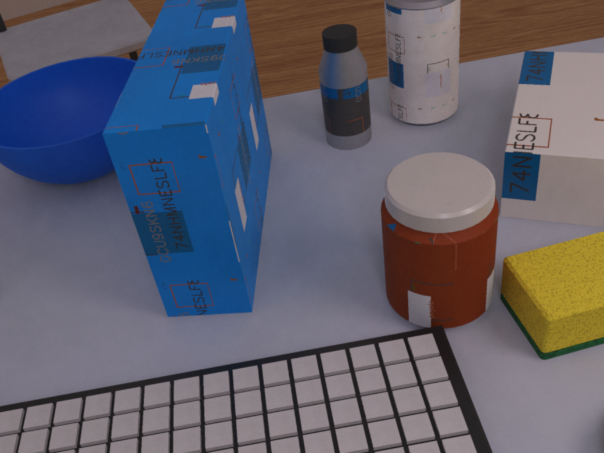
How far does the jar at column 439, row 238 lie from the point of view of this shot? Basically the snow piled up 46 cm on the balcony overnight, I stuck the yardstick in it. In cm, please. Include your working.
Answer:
True size ≈ 11.3 cm
Endpoints: (439, 152), (439, 325)
Size in the image = 325 - 152 = 173 px
Focal length ≈ 690 px
Distance = focal length × true size / size in the image = 690 × 11.3 / 173 = 45.1 cm
